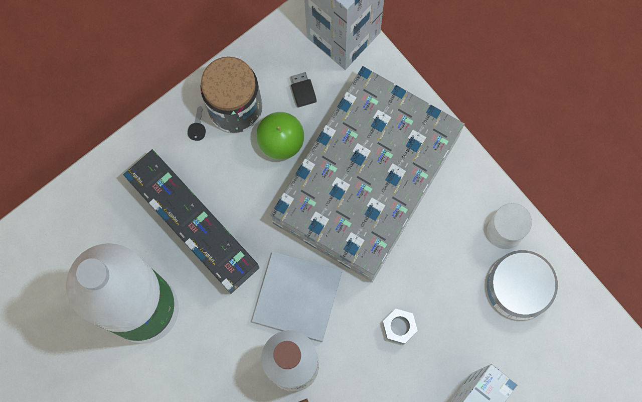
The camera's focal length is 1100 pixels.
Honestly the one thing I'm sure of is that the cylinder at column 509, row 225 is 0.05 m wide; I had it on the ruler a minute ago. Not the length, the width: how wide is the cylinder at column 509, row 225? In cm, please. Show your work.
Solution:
Actual size = 5.0 cm (your figure)
So the width is 5.0 cm.
